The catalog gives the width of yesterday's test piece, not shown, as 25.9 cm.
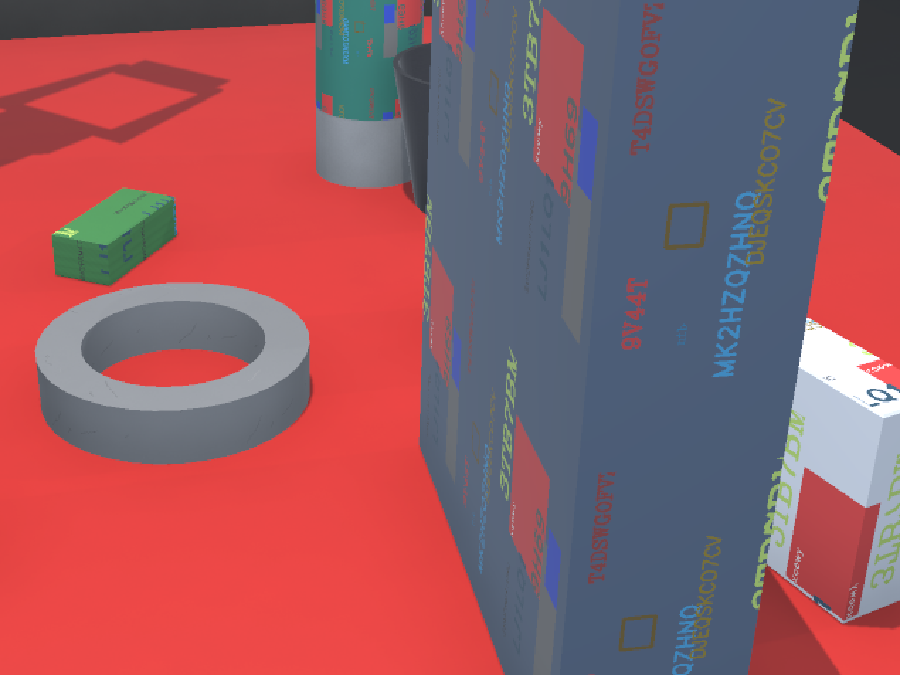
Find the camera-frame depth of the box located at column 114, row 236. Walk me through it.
True size ≈ 7.3 cm
Edges: (59, 274), (175, 197)
Size in pixels = sqrt((175 - 59)^2 + (274 - 197)^2) = 139 px
Focal length ≈ 1460 px
Distance = focal length * true size / size in pixels = 1460 * 7.3 / 139 = 76.7 cm
